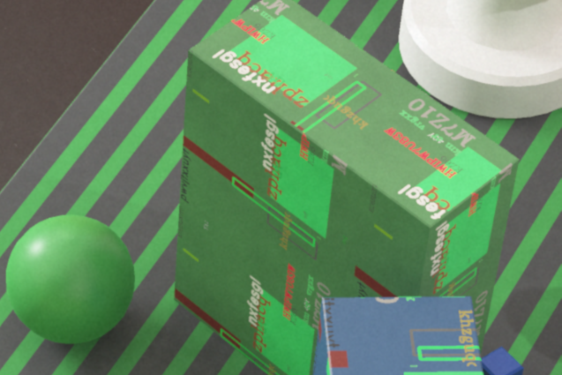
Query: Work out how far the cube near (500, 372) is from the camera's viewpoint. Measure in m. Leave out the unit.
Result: 1.43
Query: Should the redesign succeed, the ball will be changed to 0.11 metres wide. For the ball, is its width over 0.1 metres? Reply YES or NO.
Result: NO.
